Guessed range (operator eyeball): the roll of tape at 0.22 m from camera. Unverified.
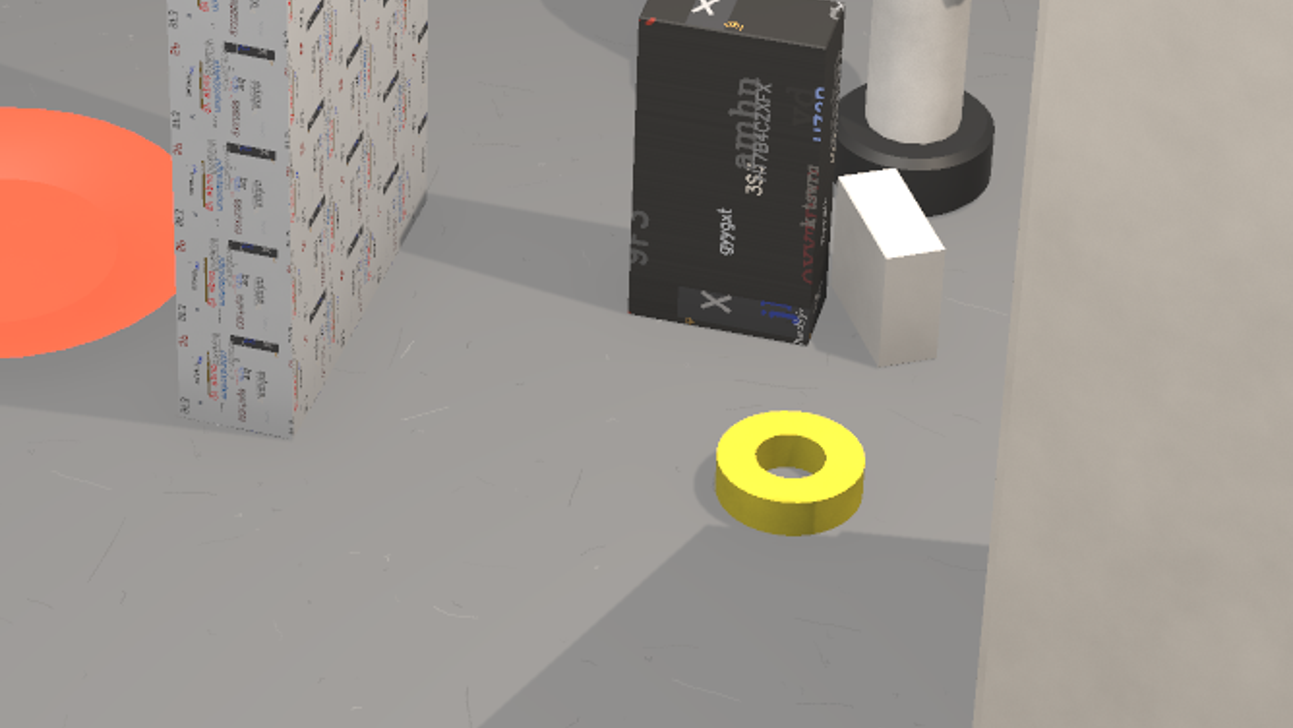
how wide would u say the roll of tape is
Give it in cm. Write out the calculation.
Depth ≈ 215.3 cm
Edges: (717, 469), (862, 477)
Apparent size = √((862 - 717)² + (477 - 469)²) = 145 px
Focal length ≈ 4800 px
Physical size = depth × apparent size / focal length = 215.3 × 145 / 4800 = 6.5 cm
